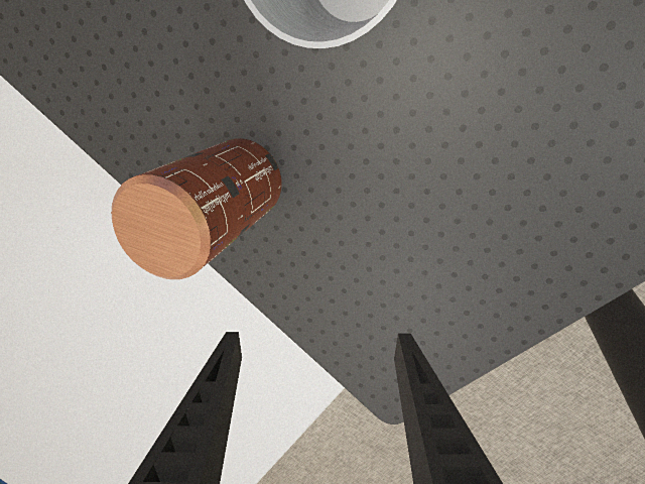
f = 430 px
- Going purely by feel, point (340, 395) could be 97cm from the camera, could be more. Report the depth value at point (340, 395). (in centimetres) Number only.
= 126.8
